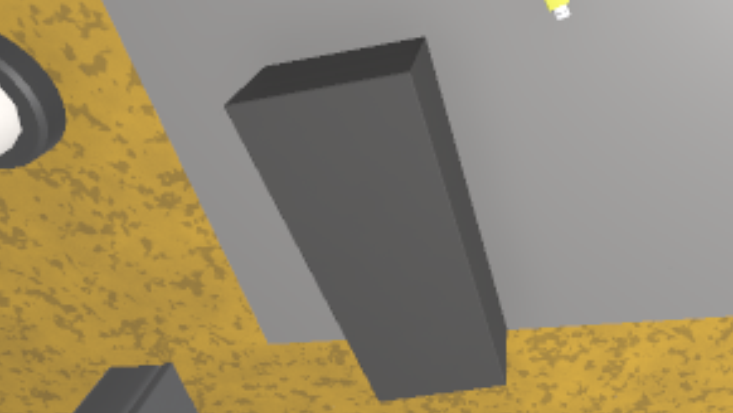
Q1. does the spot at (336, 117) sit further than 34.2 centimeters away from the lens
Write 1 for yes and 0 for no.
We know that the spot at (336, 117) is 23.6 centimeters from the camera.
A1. 0

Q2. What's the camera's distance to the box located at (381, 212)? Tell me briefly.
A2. The range from the camera to the box located at (381, 212) is 25.6 centimeters.

